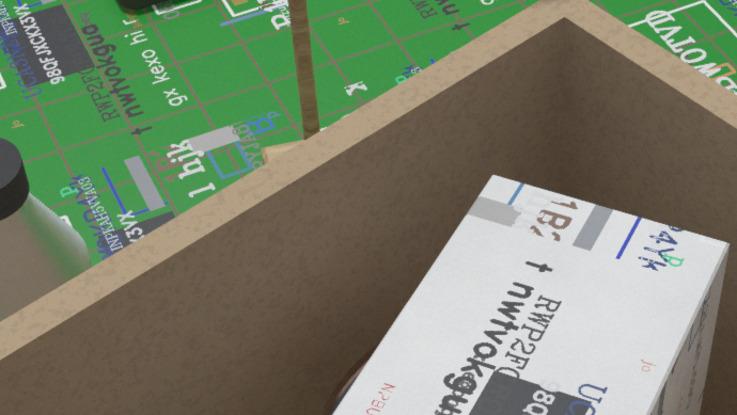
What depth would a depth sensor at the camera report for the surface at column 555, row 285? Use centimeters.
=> Approximately 45 centimeters.
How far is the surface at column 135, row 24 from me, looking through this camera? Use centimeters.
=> Approximately 88 centimeters.
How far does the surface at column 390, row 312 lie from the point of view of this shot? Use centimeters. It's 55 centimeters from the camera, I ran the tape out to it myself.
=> 55 centimeters.
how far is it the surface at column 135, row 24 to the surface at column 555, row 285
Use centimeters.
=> Approximately 49 centimeters.
